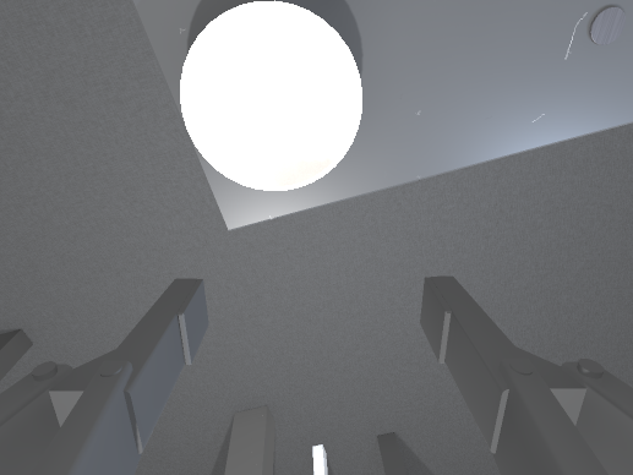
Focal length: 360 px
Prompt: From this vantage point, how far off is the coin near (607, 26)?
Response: 220 millimeters.

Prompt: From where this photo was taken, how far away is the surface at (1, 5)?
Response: 869 millimeters.

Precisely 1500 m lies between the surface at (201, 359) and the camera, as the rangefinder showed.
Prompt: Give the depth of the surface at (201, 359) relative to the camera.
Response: 1500 m can't be right. It looks like about 1452 millimeters.

